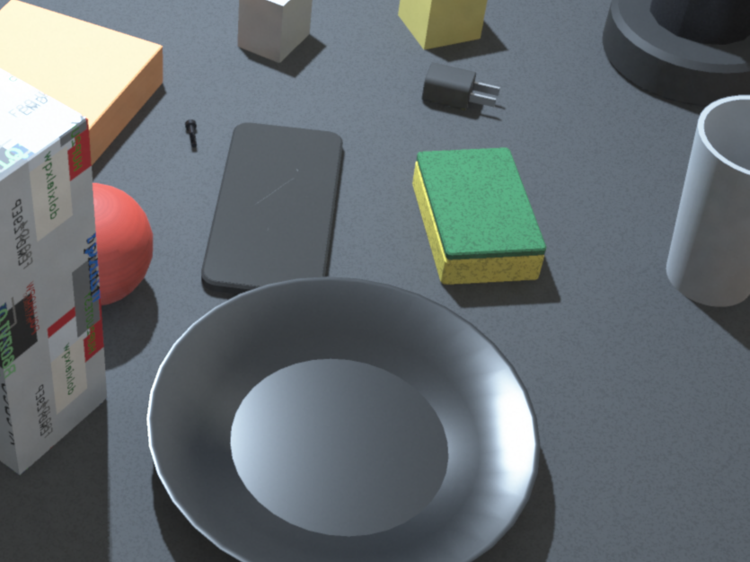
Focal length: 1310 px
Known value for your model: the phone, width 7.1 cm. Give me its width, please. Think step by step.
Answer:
Real size ≈ 7.1 cm (given)
So the width is 7.1 cm.
